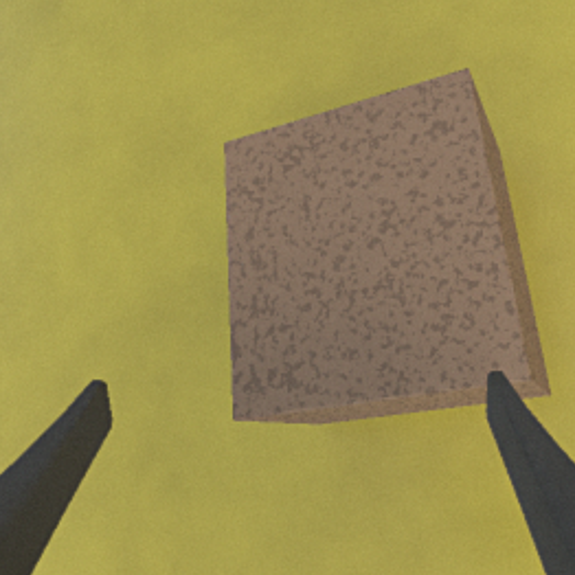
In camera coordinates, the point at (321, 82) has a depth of 31 cm.
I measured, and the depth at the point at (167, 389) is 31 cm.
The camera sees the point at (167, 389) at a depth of 31 cm.
